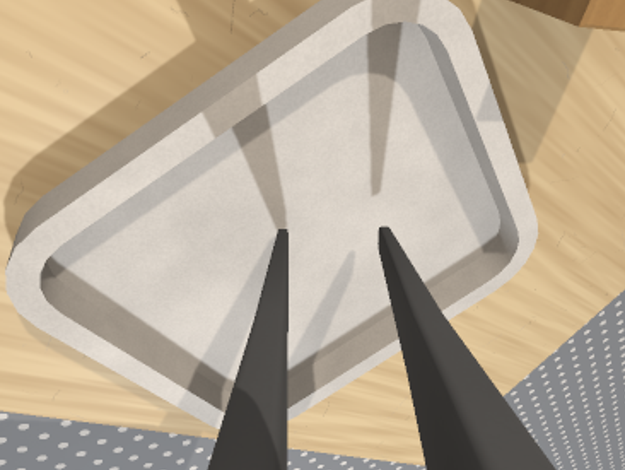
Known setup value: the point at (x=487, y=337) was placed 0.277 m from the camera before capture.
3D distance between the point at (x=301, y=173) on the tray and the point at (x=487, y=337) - 0.167 m
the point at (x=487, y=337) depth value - 0.277 m
